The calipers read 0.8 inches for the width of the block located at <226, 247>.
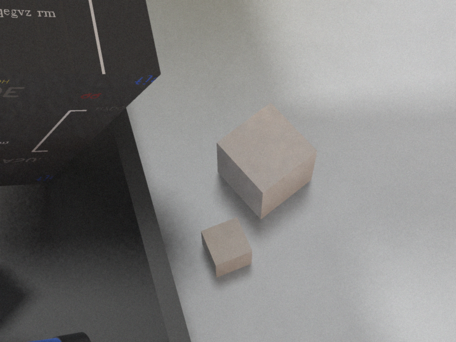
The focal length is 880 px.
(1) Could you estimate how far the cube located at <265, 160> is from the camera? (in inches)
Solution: Depth: 16.3 inches.
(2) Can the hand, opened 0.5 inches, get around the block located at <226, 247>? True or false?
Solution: false
